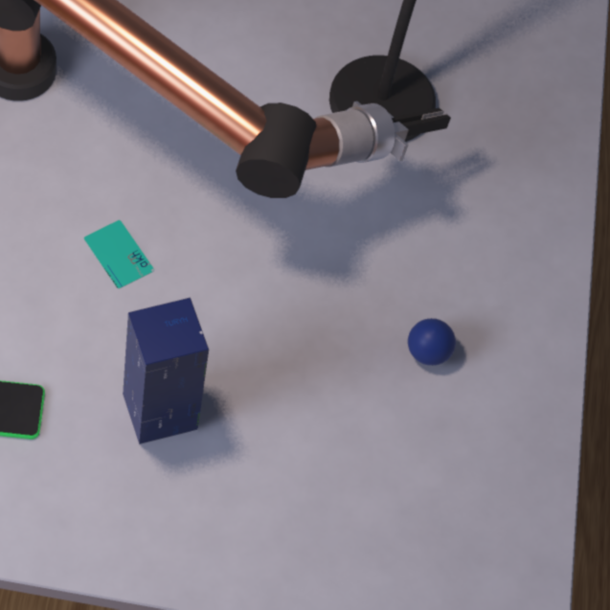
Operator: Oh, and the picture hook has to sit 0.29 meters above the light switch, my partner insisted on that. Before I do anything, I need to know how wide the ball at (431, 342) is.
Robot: Approximately 0.05 meters.
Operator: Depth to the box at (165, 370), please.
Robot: Approximately 2.23 meters.
